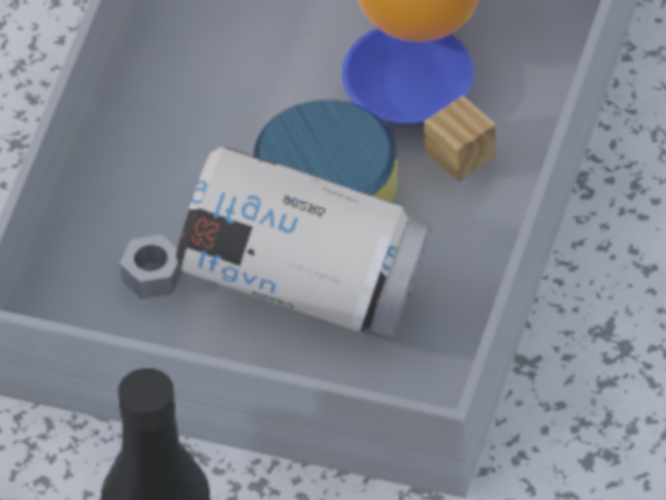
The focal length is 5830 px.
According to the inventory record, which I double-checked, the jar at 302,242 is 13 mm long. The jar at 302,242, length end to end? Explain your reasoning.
13 mm can't be right, so I'll go by the picture.
Depth ≈ 336.5 cm
Edge pixels: (190, 204), (412, 280)
Span in pixels = sqrt((412 - 190)^2 + (280 - 204)^2) = 235 px
Real span = depth * span in pixels / focal length = 336.5 * 235 / 5830 = 13.6 cm
